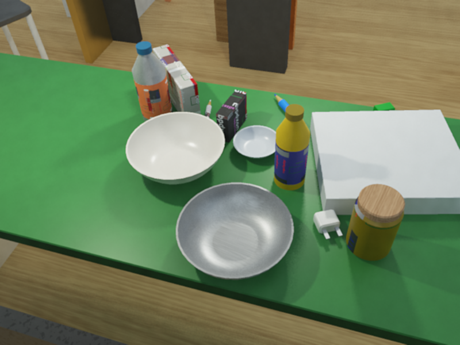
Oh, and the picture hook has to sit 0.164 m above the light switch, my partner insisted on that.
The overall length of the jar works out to 0.124 m.
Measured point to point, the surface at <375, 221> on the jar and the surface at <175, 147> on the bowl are 0.433 m apart.
